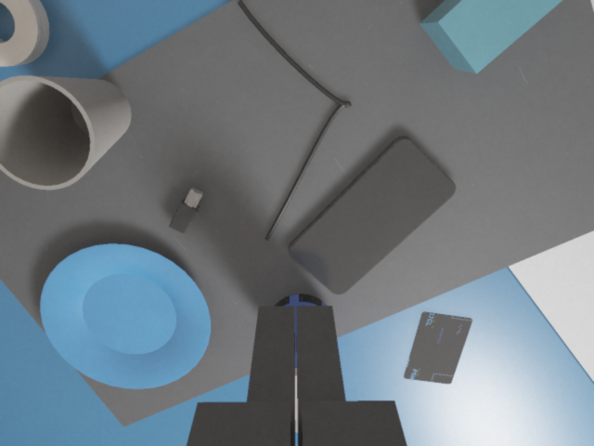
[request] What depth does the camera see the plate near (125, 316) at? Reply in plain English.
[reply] 49cm.
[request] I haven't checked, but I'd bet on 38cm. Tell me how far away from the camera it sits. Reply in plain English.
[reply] Roughly 49cm from the viewpoint.
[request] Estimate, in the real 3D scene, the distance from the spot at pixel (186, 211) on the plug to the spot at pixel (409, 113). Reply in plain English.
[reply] Estimated: 22cm.
